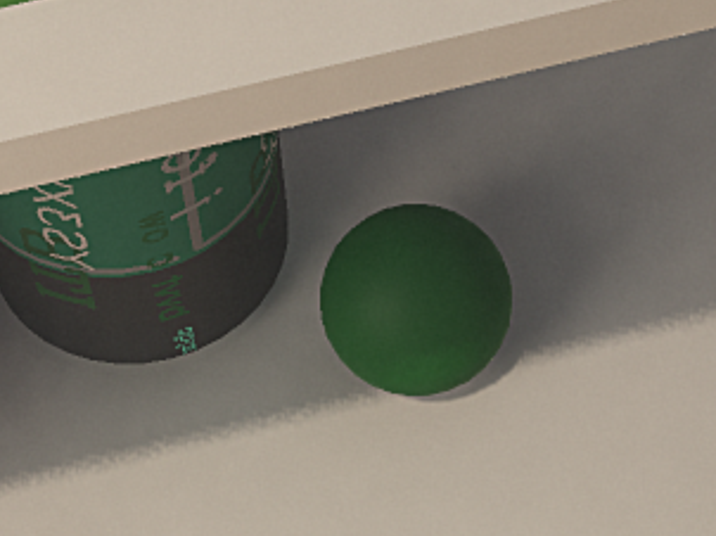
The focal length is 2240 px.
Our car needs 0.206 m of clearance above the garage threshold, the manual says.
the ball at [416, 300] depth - 0.444 m
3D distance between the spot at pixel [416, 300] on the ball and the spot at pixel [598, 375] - 0.053 m
